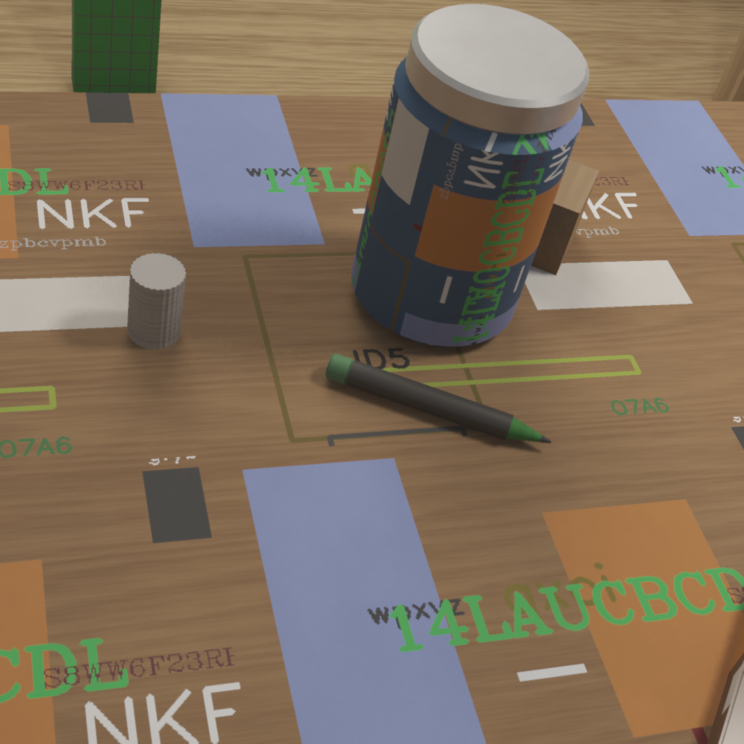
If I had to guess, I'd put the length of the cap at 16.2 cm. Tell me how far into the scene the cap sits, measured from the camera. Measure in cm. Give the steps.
Actual span ~ 3.8 cm
Edges: (151, 348), (159, 253)
Span in the image = sqrt((159 - 151)**2 + (348 - 253)**2) = 95 px
Focal length ~ 1230 px
Depth = focal length * actual span / span in the image = 1230 * 3.8 / 95 = 49.2 cm
